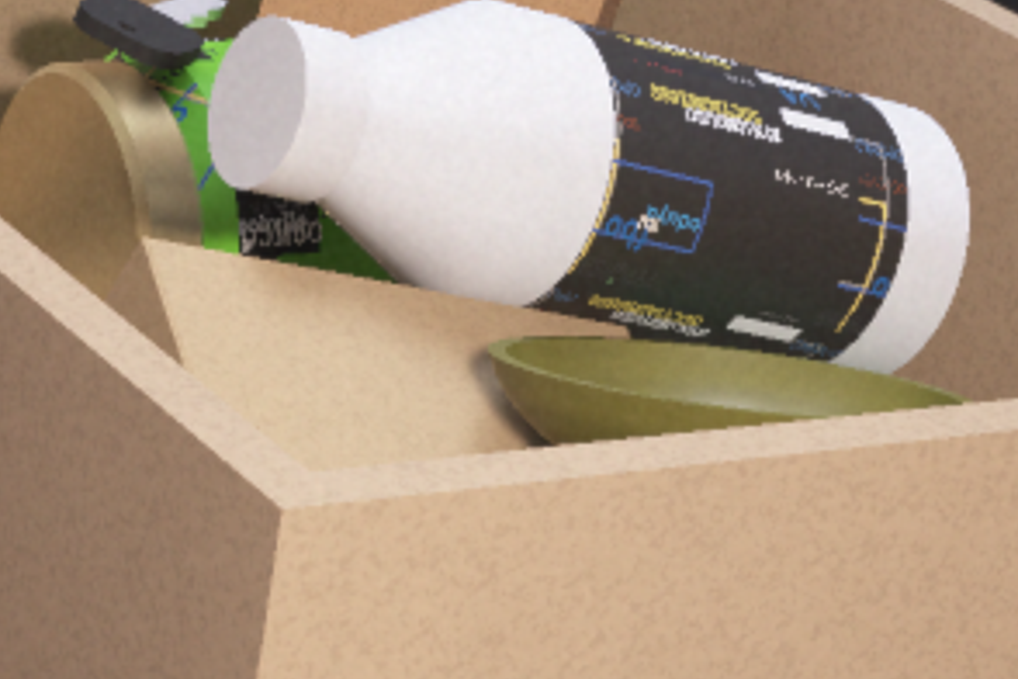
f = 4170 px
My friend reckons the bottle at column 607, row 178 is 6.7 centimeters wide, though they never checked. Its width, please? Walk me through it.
Depth ≈ 73.3 cm
Edges: (556, 313), (621, 33)
Span in pixels = sqrt((621 - 556)^2 + (313 - 33)^2) = 287 px
True span = depth * span in pixels / focal length = 73.3 * 287 / 4170 = 5.0 cm
